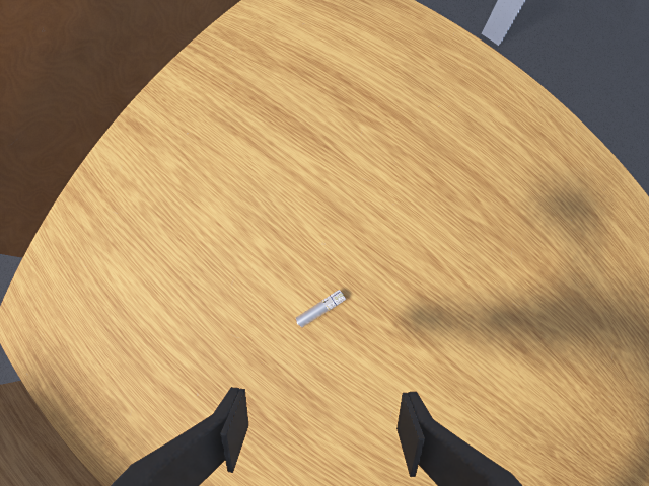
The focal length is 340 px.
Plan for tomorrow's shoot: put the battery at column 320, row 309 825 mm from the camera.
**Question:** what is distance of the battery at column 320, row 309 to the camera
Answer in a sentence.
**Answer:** The battery at column 320, row 309 is at a depth of 270 mm.

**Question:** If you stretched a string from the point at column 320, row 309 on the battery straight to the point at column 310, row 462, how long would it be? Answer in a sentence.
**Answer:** Between the point at column 320, row 309 on the battery and the point at column 310, row 462, the distance is 145 mm.

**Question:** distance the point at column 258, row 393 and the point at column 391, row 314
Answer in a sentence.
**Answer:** From the point at column 258, row 393 to the point at column 391, row 314 it is 136 mm.

